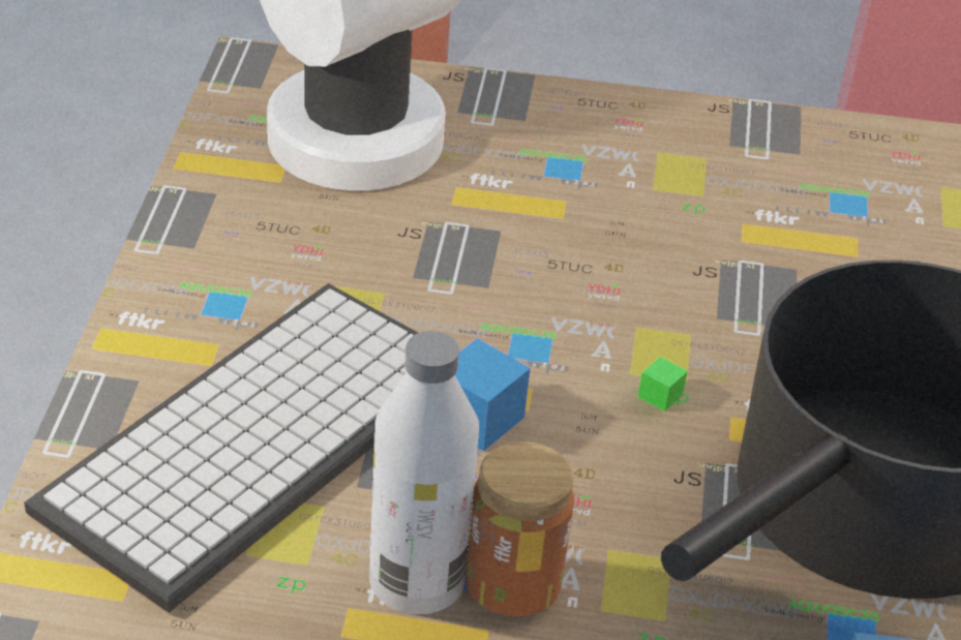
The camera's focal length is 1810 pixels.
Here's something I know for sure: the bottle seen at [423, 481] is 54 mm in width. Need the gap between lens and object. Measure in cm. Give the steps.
Actual span ≈ 5.4 cm, as given
Endpoints: (374, 469), (474, 475)
Span in the image = √((474 - 374)² + (475 - 469)²) = 100 px
Distance from the camera = focal length · actual span / span in the image = 1810 · 5.4 / 100 = 97.7 cm
